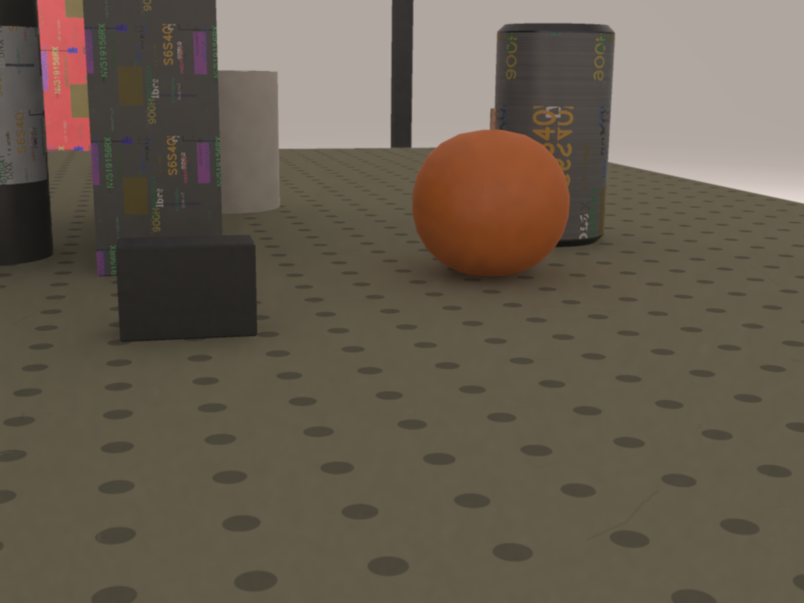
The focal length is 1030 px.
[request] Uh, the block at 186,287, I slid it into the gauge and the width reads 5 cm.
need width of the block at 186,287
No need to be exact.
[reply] 5 cm
